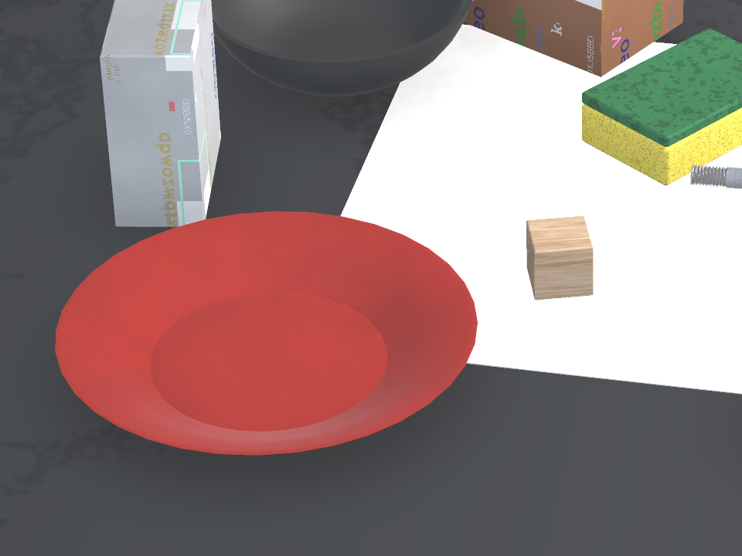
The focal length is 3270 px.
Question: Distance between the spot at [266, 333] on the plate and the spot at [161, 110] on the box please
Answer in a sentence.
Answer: The Euclidean distance from the spot at [266, 333] on the plate to the spot at [161, 110] on the box measures 0.12 m.

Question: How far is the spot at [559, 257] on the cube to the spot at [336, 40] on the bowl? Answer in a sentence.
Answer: Measured in 3D, the distance from the spot at [559, 257] on the cube to the spot at [336, 40] on the bowl is 0.25 m.

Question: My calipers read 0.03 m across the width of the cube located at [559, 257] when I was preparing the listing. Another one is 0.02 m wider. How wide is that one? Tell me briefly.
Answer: Going by the figure you gave, it's 0.05 m.

